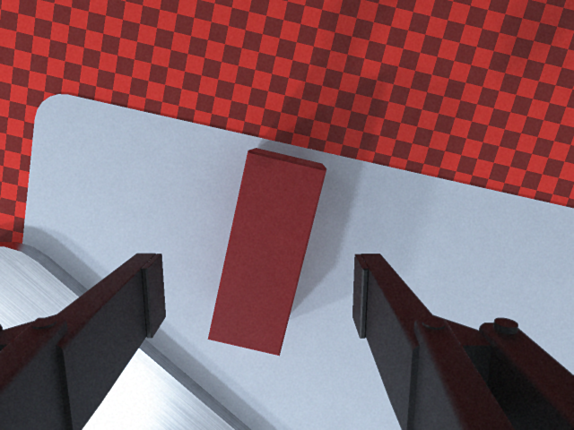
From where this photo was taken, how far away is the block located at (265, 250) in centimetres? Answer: 19.1
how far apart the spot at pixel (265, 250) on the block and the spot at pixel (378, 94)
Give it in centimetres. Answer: 10
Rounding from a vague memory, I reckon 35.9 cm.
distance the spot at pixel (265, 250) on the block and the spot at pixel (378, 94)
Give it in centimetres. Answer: 10
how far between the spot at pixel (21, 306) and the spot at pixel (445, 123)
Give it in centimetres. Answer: 25.6
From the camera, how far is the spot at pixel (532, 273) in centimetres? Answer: 22.8
